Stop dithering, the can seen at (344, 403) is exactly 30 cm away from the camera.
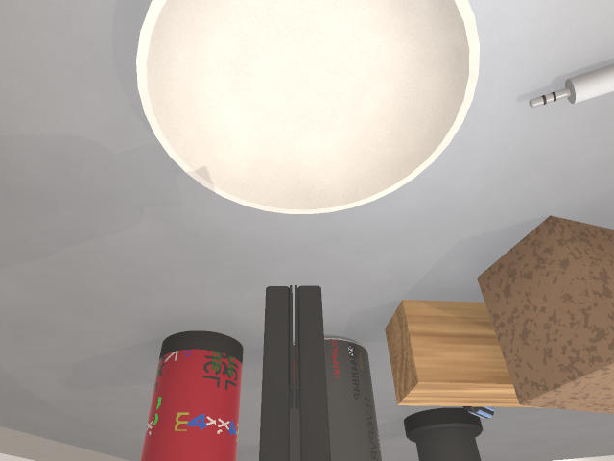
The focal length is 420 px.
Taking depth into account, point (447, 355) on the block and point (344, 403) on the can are 8 cm apart.
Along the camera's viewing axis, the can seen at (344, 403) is 30 cm out.
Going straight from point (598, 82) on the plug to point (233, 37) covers 13 cm.
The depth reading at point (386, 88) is 16 cm.
